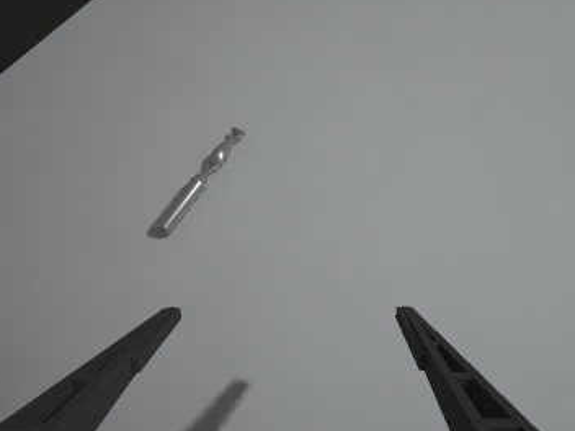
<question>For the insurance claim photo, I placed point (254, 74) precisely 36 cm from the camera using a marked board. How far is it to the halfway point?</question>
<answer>18 cm</answer>
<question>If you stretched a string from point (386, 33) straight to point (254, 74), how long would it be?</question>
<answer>About 13 cm</answer>
